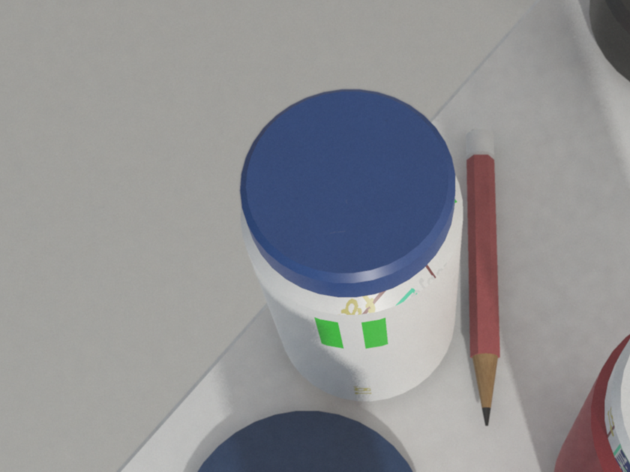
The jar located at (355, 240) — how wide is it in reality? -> Probably around 61 millimeters.
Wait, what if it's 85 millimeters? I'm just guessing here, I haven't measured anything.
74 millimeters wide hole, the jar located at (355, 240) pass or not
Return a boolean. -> true
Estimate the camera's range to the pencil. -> The pencil sits about 407 millimeters away.
